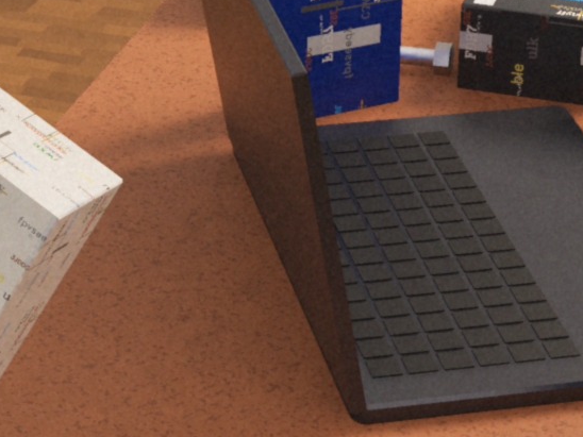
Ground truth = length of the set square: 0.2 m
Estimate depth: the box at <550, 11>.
1.574 m.
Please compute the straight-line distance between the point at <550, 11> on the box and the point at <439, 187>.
0.175 m.
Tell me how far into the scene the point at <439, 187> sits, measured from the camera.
1.463 m.
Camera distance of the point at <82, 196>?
0.964 m.
